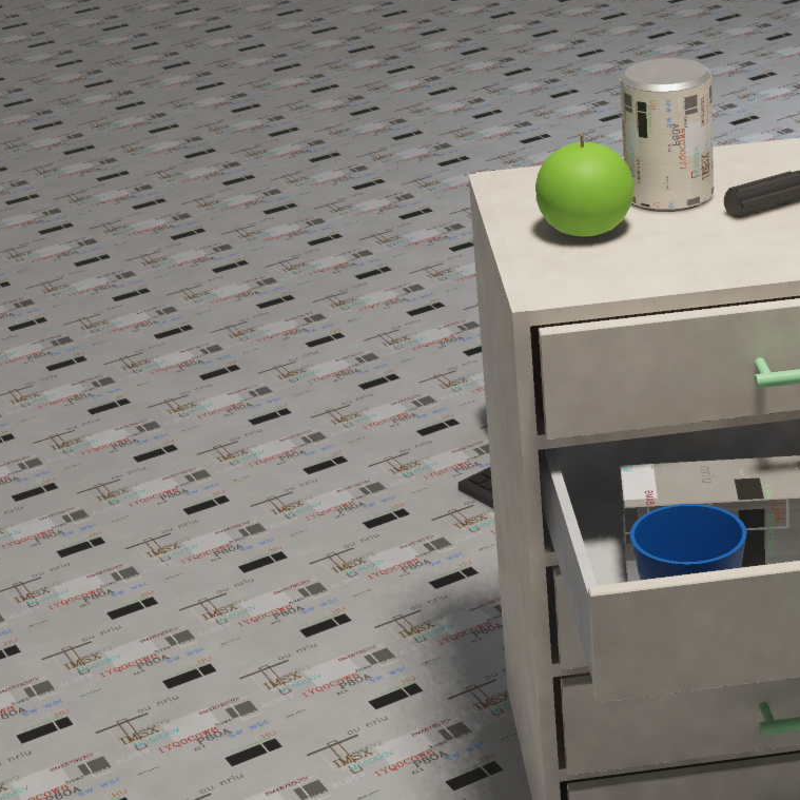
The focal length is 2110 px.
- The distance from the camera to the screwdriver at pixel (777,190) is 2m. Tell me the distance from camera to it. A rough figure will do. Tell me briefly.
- 2m, going by the figure you gave.
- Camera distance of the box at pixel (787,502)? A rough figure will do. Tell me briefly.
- 1.9m from the camera.
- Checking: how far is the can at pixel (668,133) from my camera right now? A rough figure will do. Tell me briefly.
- 2m from the camera.
